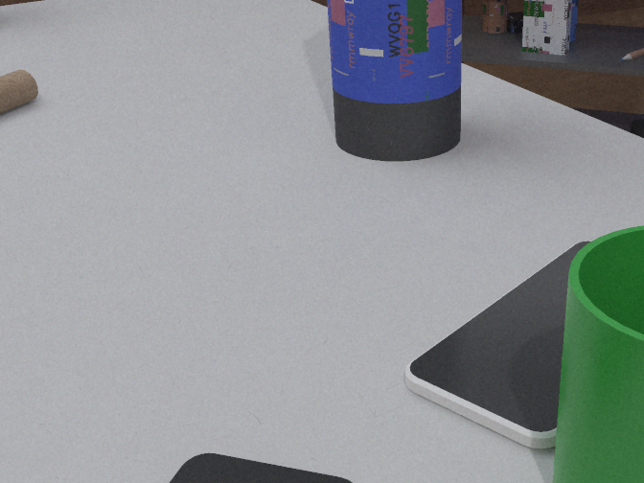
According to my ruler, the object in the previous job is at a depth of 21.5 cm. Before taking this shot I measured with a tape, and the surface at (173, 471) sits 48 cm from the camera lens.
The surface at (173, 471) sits 48 cm from the camera.
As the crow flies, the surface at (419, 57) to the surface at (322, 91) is 24.8 cm.
